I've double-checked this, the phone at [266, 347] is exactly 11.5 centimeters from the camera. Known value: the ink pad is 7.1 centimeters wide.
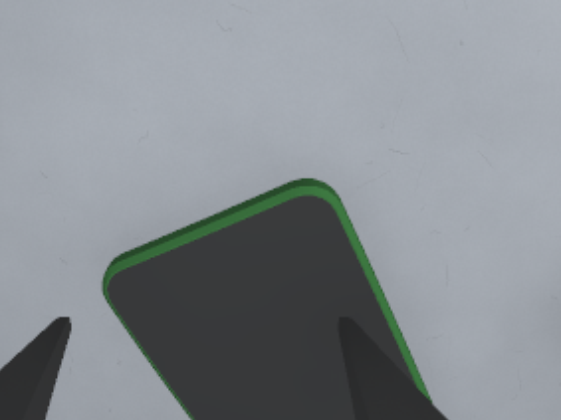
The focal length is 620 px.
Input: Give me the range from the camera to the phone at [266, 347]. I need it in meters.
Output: 0.115 meters
